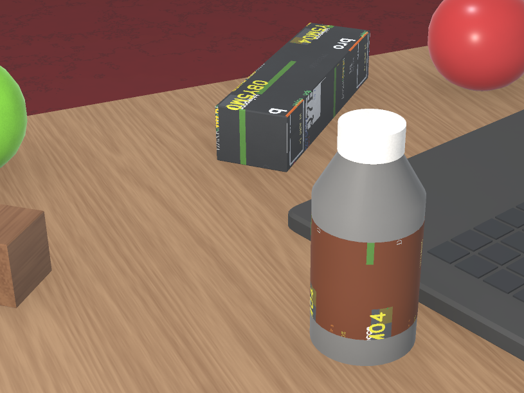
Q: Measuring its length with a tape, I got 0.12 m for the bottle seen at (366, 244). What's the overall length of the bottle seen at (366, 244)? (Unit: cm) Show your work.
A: Actual size = 12.0 cm (from the question)
So the length is 12.0 cm.
